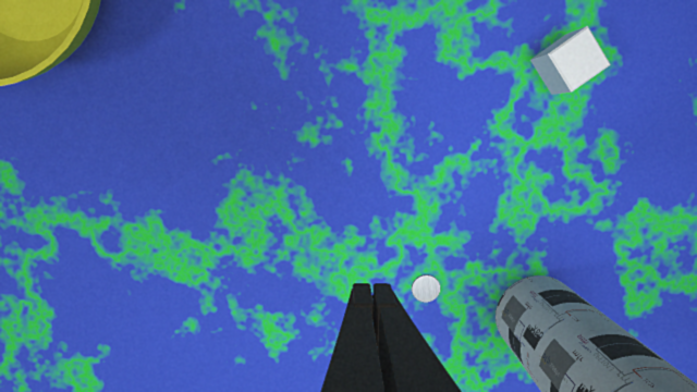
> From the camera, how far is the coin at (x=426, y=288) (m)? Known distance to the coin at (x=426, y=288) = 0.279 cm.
Roughly 0.279 m. The 0.279 cm figure must have the wrong number or unit.
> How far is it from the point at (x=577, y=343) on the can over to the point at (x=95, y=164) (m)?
Around 0.287 m, point to point.
